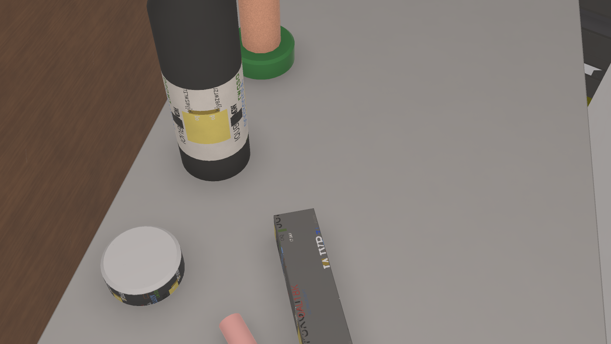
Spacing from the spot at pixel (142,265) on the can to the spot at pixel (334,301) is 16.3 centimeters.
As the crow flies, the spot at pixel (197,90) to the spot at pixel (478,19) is 42.2 centimeters.
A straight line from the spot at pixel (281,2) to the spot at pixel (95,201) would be 46.8 centimeters long.
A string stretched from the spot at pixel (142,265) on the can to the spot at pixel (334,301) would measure 16.3 centimeters.
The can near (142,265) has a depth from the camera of 51 centimeters.
